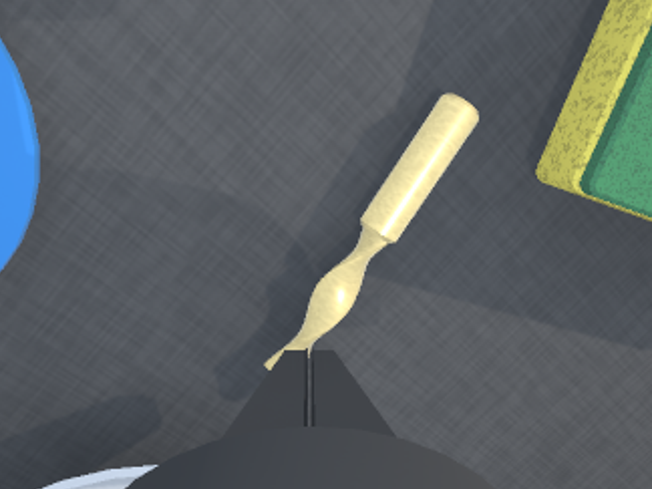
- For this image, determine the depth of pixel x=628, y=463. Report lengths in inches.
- About 8 inches.
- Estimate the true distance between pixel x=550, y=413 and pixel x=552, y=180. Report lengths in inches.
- My estimate is 3.4 inches.
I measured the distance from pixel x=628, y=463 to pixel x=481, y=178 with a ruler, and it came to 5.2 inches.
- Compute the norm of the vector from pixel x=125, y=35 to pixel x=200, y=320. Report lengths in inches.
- 2.9 inches
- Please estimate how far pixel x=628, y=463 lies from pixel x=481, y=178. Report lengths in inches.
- 5.2 inches
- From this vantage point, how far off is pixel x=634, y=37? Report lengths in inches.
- The depth is 5.5 inches.
